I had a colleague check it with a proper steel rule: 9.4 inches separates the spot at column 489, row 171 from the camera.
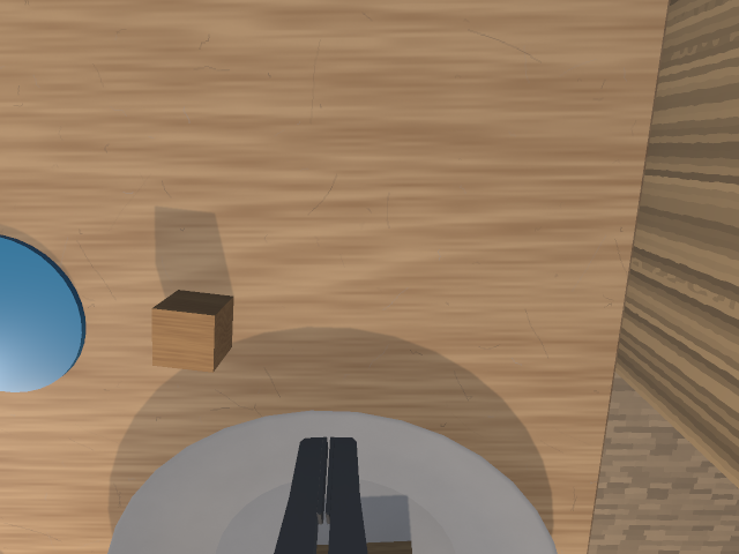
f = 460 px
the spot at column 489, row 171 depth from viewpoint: 9.4 inches.
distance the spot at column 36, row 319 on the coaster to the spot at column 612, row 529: 50.8 inches.
